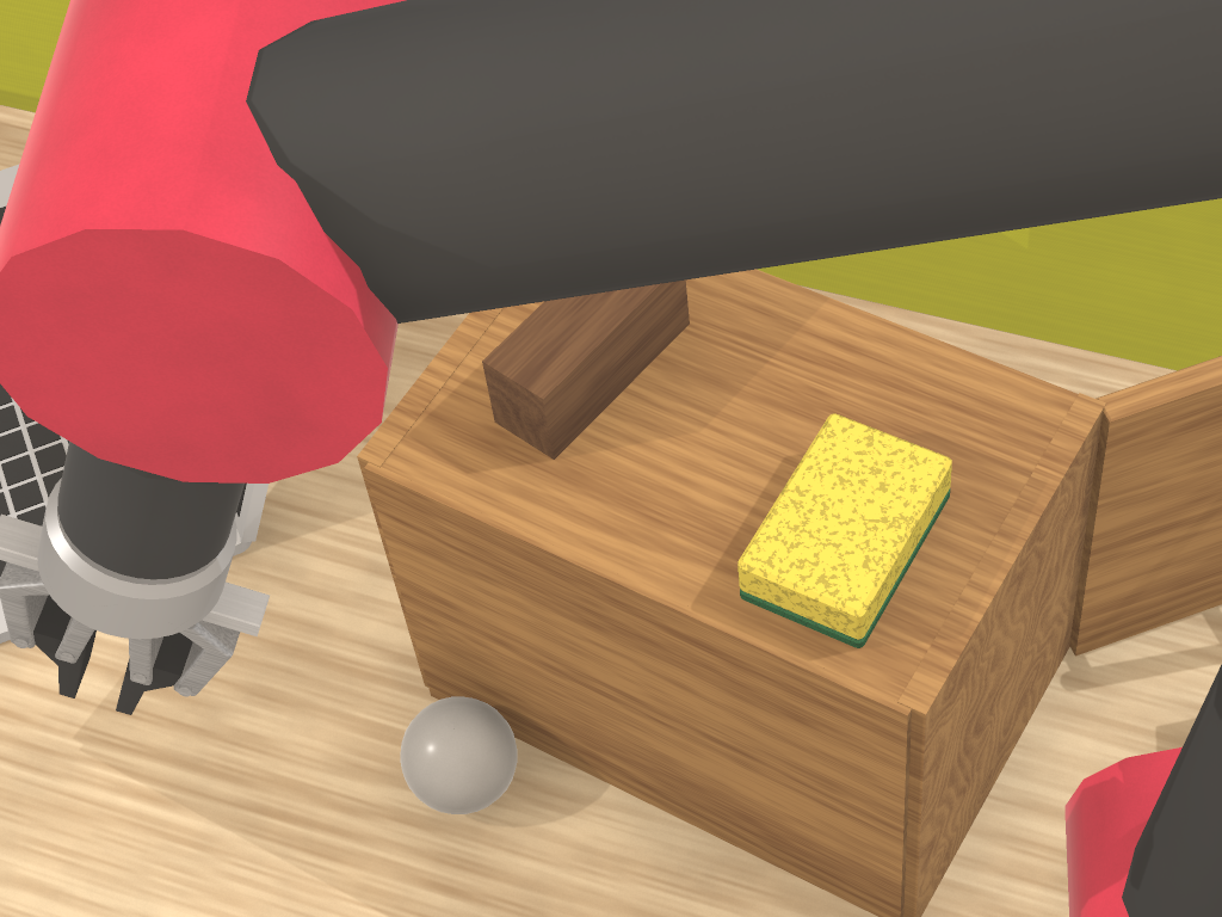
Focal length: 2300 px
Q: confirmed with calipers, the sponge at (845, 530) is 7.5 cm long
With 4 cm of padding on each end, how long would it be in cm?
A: 15.5 cm.
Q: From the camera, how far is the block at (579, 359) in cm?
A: 81.5 cm.
